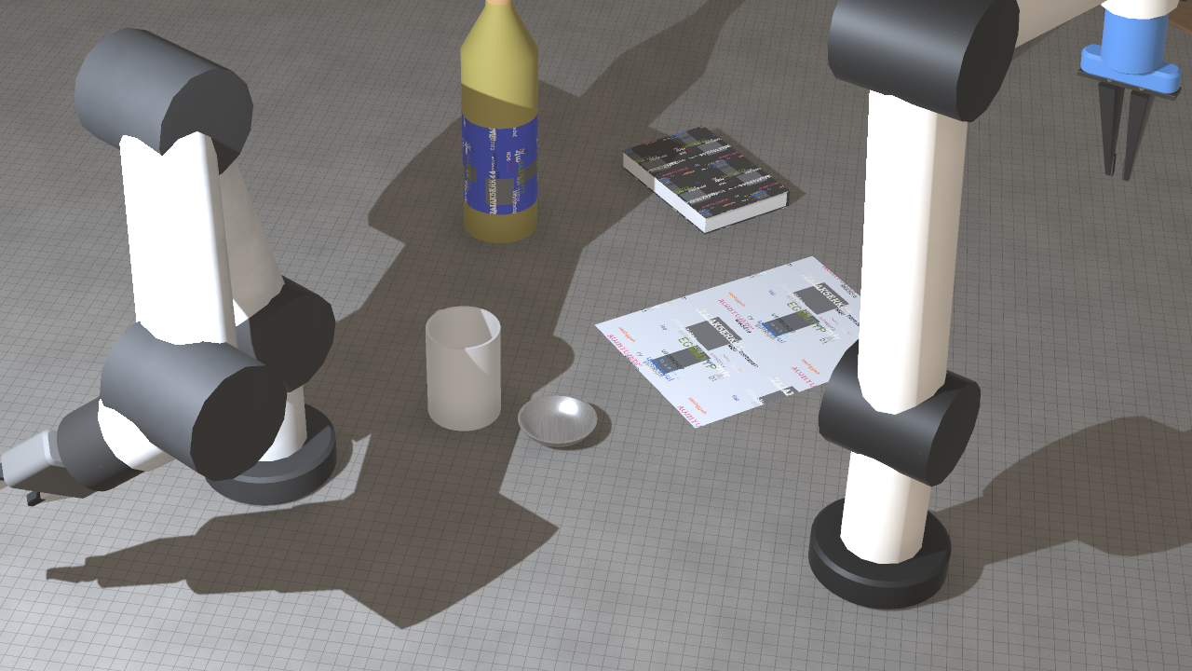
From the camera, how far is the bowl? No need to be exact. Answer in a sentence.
The bowl is at a depth of 2m.
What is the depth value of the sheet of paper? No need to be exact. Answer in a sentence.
Seen from the camera, the sheet of paper lies at a depth of 2.1m.
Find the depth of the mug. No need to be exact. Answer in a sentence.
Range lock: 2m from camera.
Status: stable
The z-distance from the camera to the mug is 2m.
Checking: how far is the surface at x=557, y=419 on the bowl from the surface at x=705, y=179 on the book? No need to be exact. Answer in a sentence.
As the crow flies, the surface at x=557, y=419 on the bowl to the surface at x=705, y=179 on the book is 0.5m.
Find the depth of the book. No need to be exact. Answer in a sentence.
The camera sees the book at a depth of 2.4m.
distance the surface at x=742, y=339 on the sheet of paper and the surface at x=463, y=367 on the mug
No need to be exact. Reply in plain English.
Straight-line distance, the surface at x=742, y=339 on the sheet of paper to the surface at x=463, y=367 on the mug: 0.4m.
